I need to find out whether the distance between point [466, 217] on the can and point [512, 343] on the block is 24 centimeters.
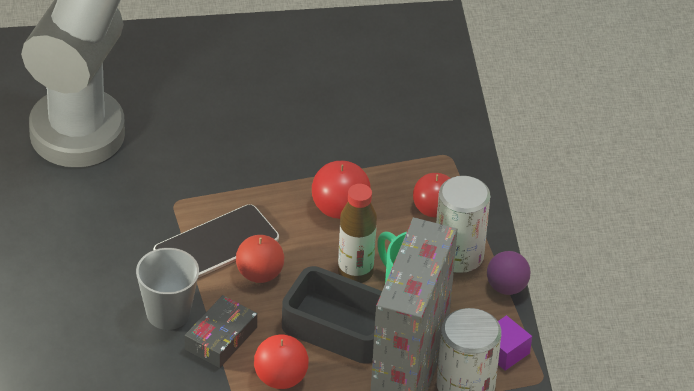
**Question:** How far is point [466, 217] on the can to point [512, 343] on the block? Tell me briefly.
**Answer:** From point [466, 217] on the can to point [512, 343] on the block it is 17 centimeters.

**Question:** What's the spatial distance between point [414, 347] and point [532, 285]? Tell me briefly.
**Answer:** The distance from point [414, 347] to point [532, 285] is 124 centimeters.

